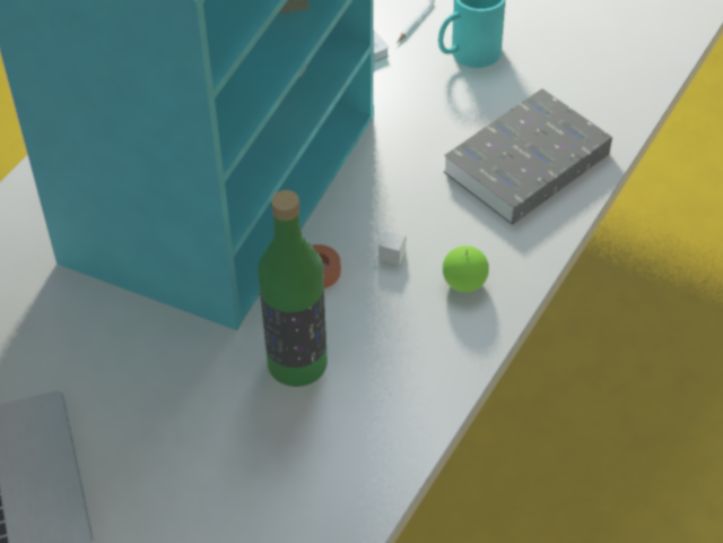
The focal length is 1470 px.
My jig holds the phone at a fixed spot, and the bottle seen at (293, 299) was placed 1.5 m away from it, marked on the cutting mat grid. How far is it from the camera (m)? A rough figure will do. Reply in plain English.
1.5 m, going by the figure you gave.
